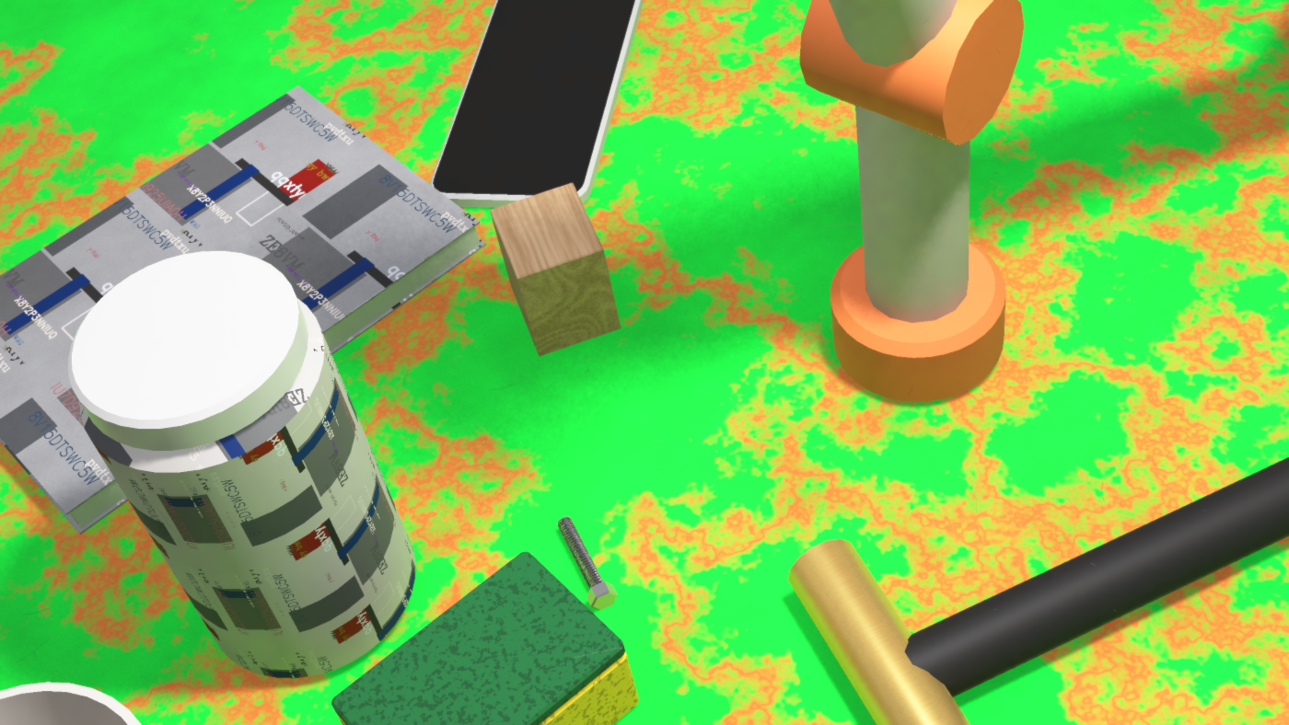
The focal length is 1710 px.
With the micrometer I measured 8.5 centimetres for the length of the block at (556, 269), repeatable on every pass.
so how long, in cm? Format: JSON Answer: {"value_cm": 8.5}
